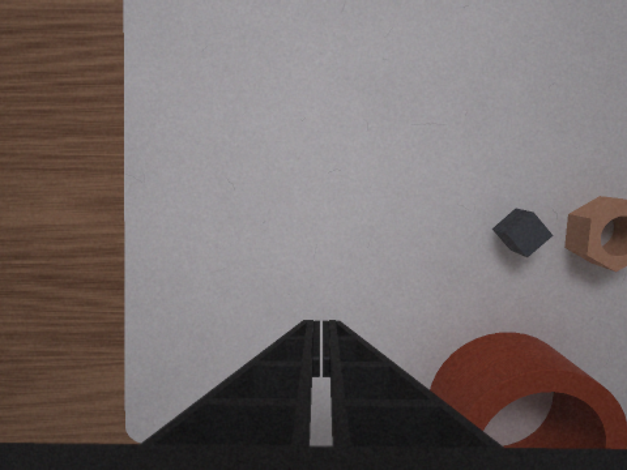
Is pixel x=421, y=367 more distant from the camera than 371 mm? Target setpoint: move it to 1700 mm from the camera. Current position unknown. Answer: no
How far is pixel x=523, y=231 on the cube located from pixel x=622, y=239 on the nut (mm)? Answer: Going straight from pixel x=523, y=231 on the cube to pixel x=622, y=239 on the nut covers 72 mm.
